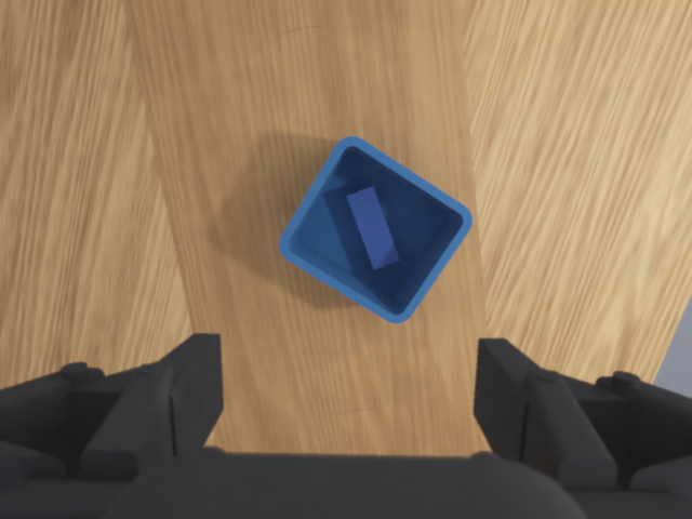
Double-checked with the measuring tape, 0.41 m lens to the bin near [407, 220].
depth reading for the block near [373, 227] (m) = 0.39
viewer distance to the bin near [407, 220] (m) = 0.41
